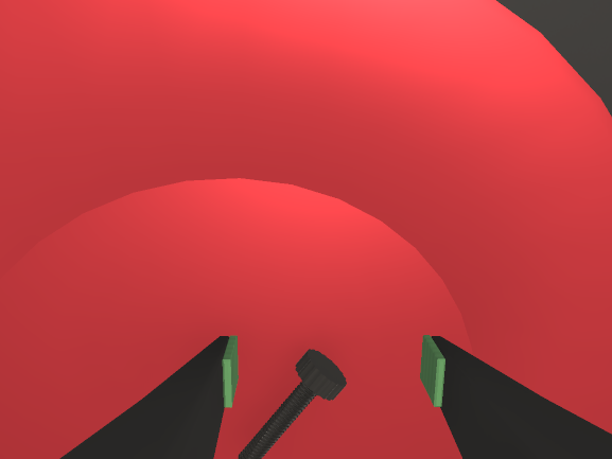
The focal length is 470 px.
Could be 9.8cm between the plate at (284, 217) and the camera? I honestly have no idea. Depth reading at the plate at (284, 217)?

Approximately 12.6cm

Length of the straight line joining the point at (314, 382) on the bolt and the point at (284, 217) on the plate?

Approximately 4.5cm

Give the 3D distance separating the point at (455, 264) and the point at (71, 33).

Approximately 11.2cm

